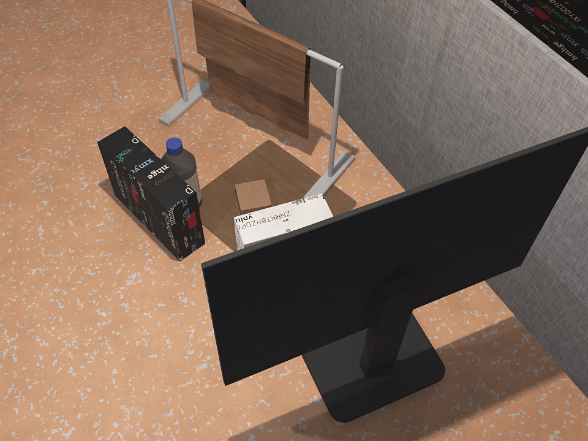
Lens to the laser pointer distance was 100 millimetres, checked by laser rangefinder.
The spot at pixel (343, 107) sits 2029 millimetres from the camera.
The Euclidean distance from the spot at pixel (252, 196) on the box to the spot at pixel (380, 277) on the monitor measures 488 millimetres.
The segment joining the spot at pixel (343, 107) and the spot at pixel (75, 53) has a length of 825 millimetres.
